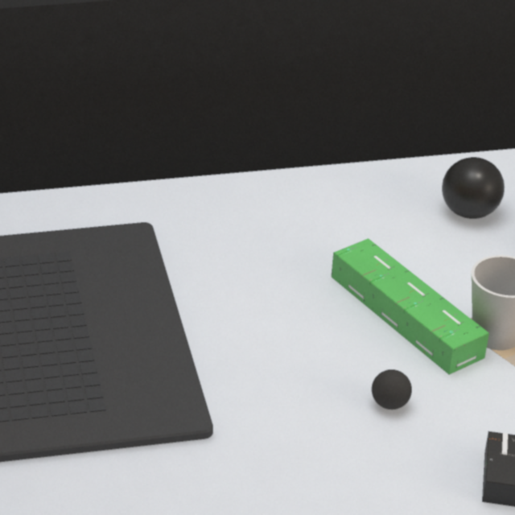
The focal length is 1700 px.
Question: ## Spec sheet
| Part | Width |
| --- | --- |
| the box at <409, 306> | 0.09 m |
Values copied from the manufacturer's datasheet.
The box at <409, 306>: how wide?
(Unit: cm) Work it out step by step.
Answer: True size = 9.0 cm (given)
There's nothing to calculate: the width is 9.0 cm.
